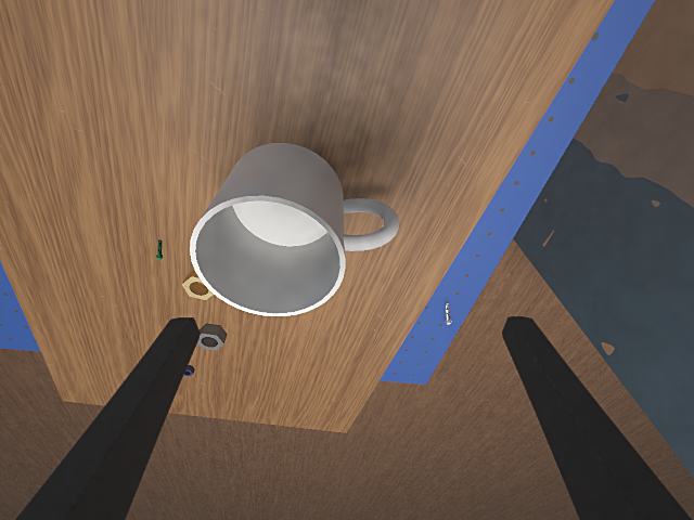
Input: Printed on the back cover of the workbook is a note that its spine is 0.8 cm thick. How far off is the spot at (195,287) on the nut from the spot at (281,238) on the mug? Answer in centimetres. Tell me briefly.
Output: Straight line: 10 cm.
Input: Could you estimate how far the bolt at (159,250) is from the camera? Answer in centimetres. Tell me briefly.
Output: The depth is 28 cm.
